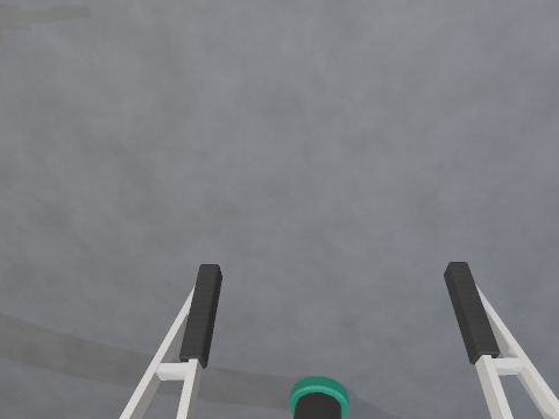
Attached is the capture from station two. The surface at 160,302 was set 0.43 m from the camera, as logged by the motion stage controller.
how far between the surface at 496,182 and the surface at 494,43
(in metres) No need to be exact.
0.11
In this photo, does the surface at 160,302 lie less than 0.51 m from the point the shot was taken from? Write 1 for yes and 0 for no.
1
